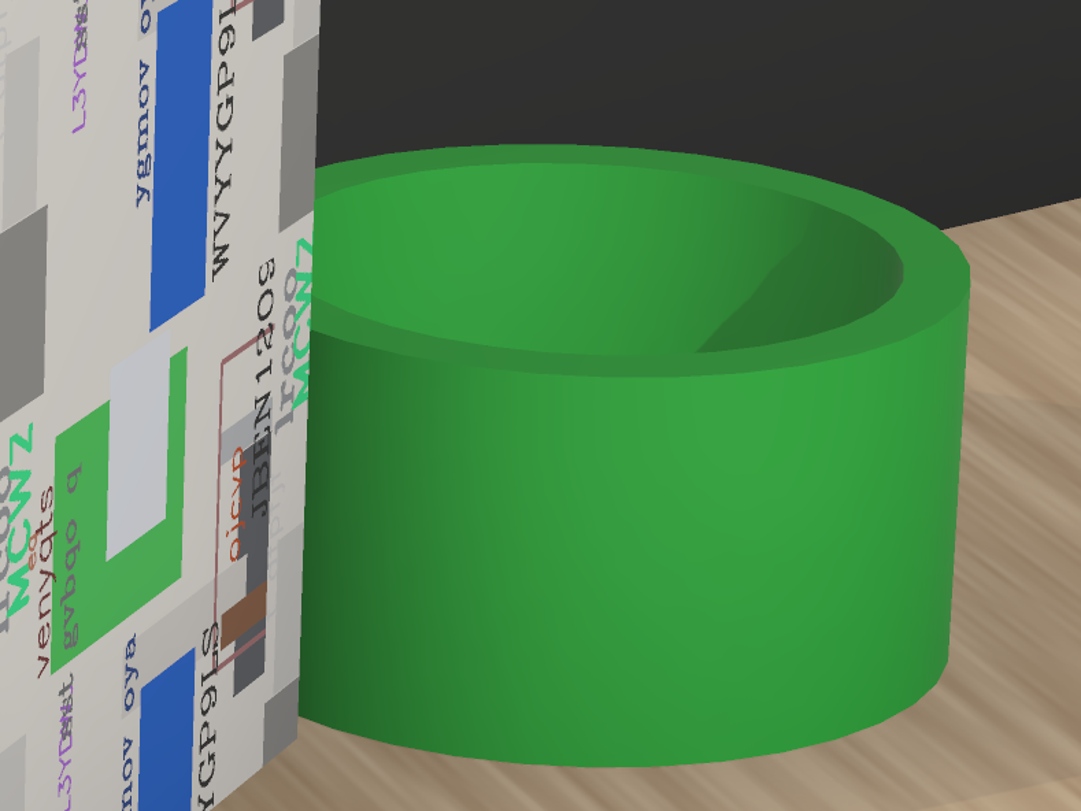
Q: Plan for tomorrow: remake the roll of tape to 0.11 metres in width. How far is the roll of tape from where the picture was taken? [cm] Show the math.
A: Actual size ≈ 8.0 cm
Edge pixels: (307, 447), (958, 467)
Apparent size = √((958 − 307)² + (467 − 447)²) = 651 px
Focal length ≈ 8190 px
Depth = focal length × actual size ÷ apparent size = 8190 × 8.0 ÷ 651 = 100.6 cm
